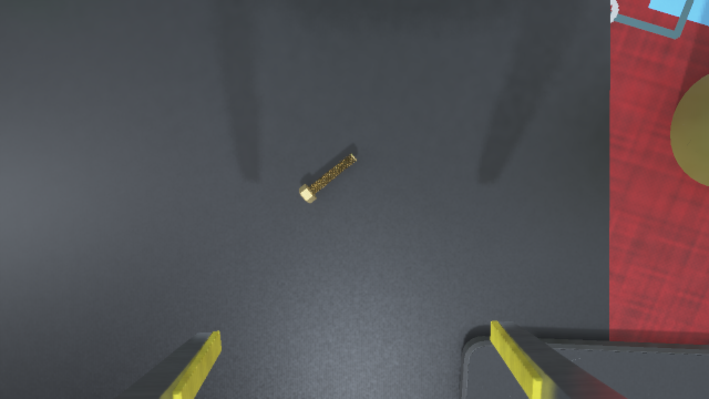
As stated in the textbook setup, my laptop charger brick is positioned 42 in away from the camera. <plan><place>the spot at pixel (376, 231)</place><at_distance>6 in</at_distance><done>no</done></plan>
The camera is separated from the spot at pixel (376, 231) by 7.7 in.
